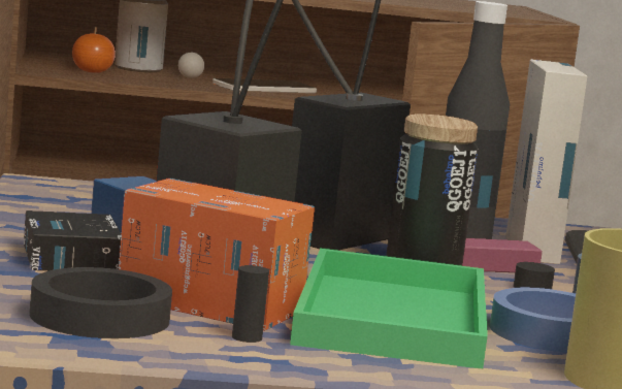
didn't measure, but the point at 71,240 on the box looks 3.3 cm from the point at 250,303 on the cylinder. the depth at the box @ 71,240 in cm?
121.3 cm.

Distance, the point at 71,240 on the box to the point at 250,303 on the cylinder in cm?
20.4 cm.

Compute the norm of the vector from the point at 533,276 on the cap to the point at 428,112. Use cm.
74.7 cm.

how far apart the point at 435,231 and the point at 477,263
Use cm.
8.4 cm.

